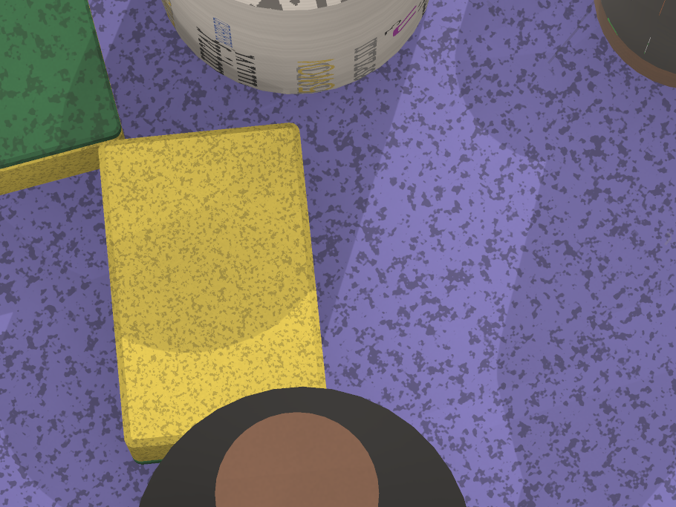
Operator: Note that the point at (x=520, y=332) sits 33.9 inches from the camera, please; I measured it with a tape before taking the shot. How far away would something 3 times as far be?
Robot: 101.7 inches
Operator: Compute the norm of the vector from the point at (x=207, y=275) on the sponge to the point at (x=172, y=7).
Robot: 3.1 inches
